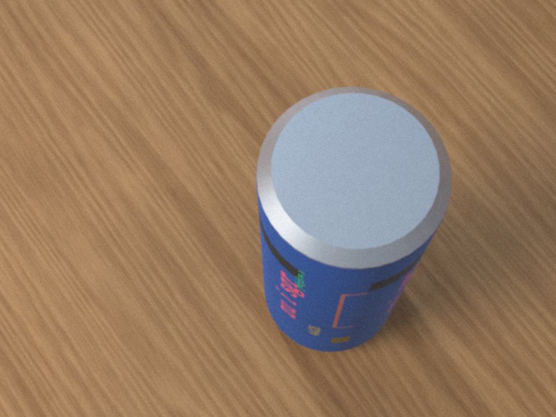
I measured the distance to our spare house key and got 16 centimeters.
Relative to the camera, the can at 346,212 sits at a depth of 22 centimeters.
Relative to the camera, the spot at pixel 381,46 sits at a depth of 39 centimeters.
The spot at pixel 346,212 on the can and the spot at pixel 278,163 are 2 centimeters apart.
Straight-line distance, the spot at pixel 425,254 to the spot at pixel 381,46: 10 centimeters.
